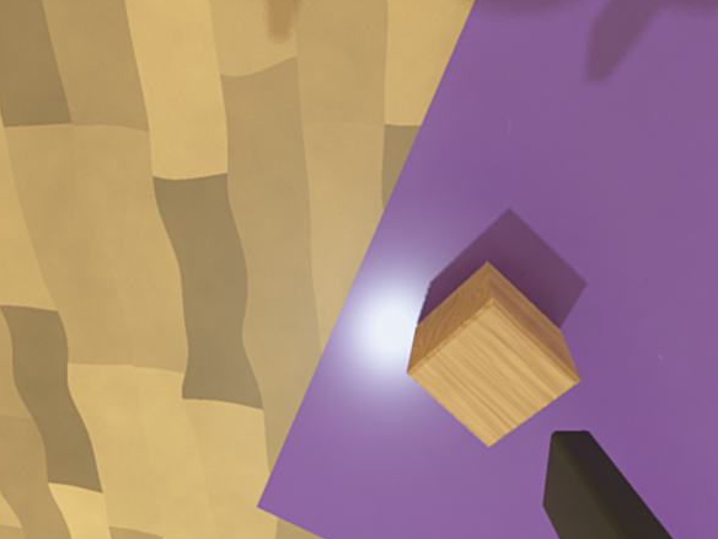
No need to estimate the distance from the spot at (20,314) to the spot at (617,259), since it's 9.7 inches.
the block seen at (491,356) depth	6 inches
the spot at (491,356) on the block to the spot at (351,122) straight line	3.5 inches
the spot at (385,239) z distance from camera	7.2 inches
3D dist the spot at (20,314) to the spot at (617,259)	9.7 inches
